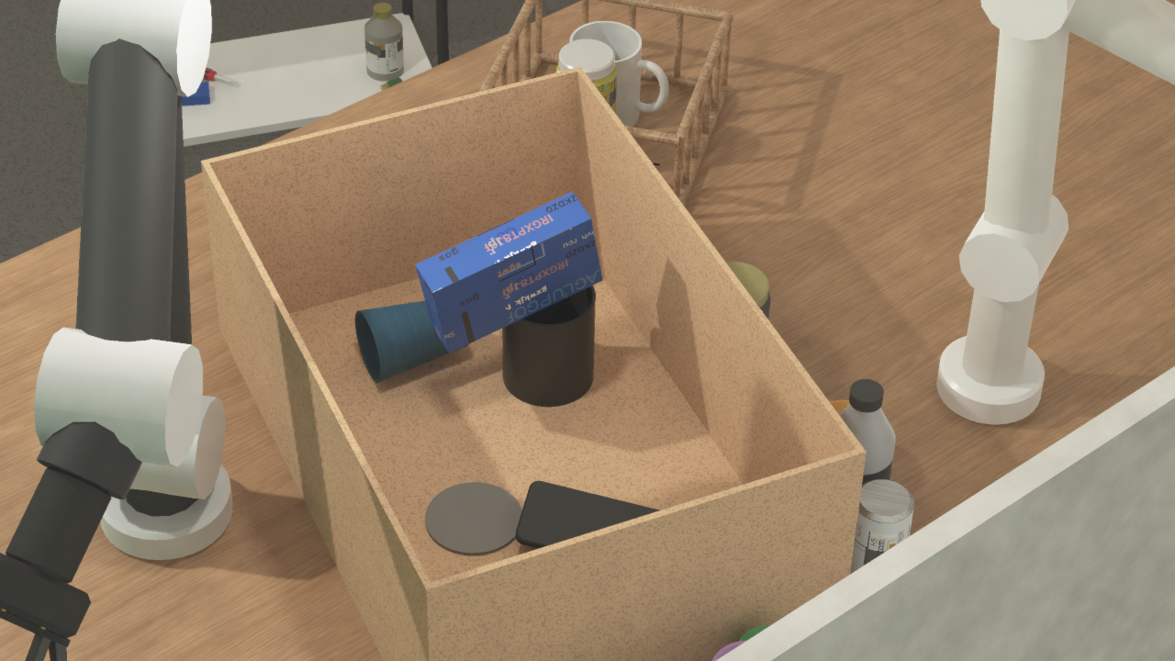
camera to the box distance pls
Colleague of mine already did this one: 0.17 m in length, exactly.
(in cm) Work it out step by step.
Real size ~ 17.0 cm (as stated)
Opposite edges: (428, 310), (593, 233)
Size in pixels = sqrt((593 - 428)**2 + (310 - 233)**2) = 182 px
Focal length ~ 2450 px
Depth = focal length * real size / size in pixels = 2450 * 17.0 / 182 = 228.8 cm
